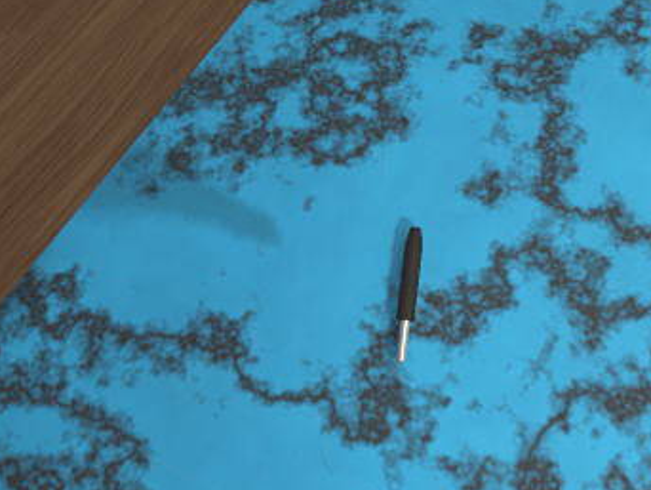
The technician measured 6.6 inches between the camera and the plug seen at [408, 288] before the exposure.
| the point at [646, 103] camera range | 7.3 inches |
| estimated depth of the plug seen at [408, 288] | 6.6 inches |
